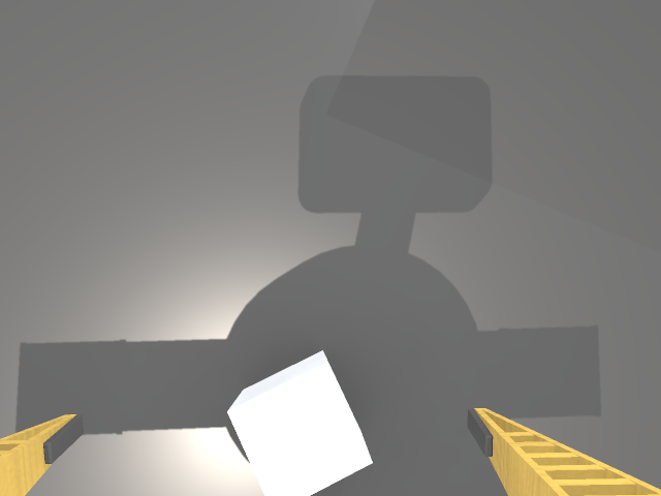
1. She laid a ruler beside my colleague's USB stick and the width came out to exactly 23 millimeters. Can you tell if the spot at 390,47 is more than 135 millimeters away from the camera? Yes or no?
yes
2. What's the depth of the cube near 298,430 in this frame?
roughly 118 millimeters
